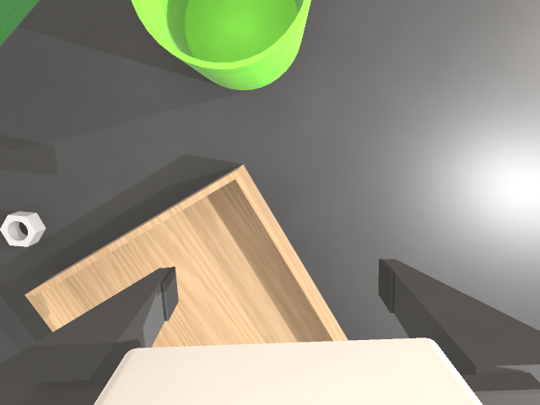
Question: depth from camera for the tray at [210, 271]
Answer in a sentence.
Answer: The tray at [210, 271] sits about 31 centimeters away.

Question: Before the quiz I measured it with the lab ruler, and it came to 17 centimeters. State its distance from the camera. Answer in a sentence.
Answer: The depth is 17 centimeters.

